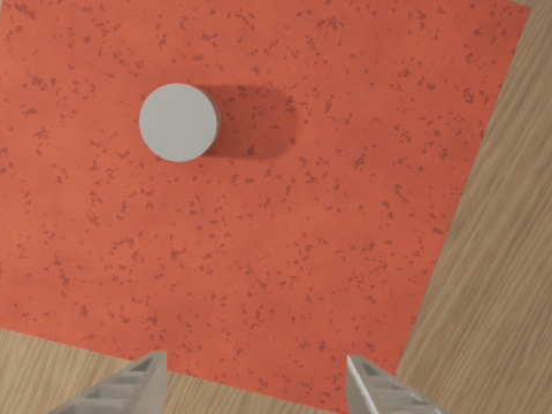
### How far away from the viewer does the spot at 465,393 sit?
20 inches

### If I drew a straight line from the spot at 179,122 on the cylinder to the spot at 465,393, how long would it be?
14.8 inches

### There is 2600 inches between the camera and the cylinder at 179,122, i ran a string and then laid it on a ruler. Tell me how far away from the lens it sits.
Roughly 15.5 inches. The 2600 inches figure must have the wrong number or unit.

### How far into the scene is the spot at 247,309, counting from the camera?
18.9 inches

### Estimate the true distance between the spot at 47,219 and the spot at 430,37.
14.6 inches

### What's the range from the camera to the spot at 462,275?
19 inches

